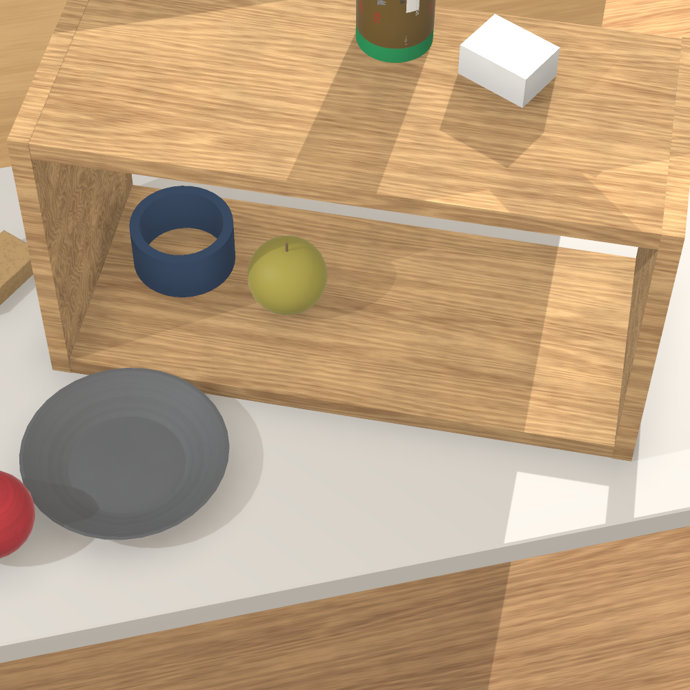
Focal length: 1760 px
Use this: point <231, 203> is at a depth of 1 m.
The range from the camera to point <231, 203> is 1 m.
